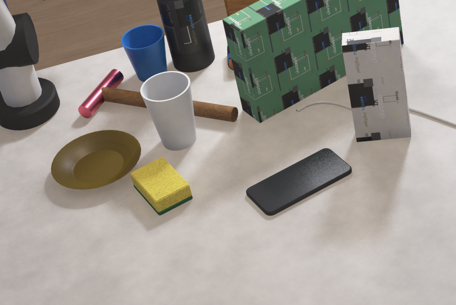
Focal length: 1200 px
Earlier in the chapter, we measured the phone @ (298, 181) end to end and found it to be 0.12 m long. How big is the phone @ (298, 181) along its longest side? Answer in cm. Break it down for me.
Real span = 12.0 cm, as given
Answer: 12.0 cm
